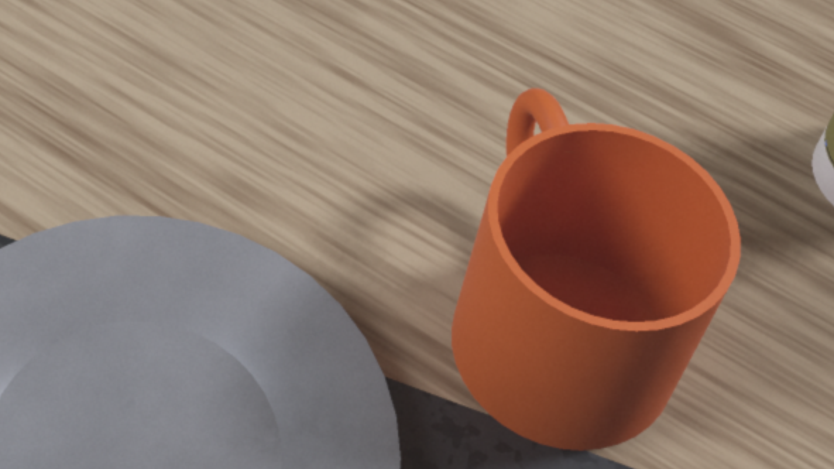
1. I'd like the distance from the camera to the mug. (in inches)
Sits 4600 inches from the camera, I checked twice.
Roughly 22.6 inches. The 4600 inches figure must have the wrong number or unit.
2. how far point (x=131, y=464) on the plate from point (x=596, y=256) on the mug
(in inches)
roughly 7.4 inches
